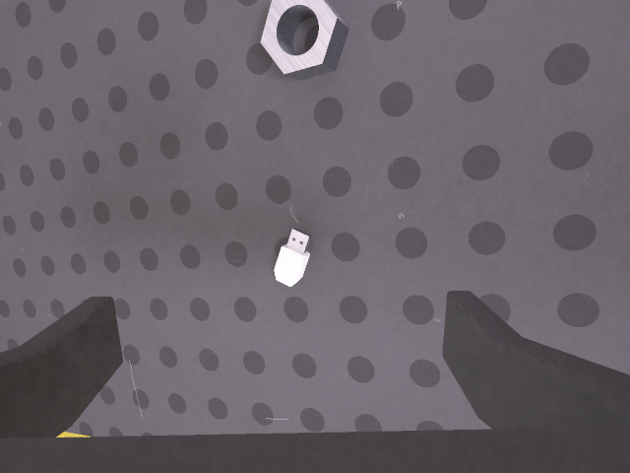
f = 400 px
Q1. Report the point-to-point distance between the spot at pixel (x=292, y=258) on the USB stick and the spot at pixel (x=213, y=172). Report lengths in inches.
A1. It's about 3.2 inches.

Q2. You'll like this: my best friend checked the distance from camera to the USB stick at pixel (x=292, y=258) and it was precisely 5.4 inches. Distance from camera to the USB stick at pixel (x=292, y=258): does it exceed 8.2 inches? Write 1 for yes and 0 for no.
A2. 0

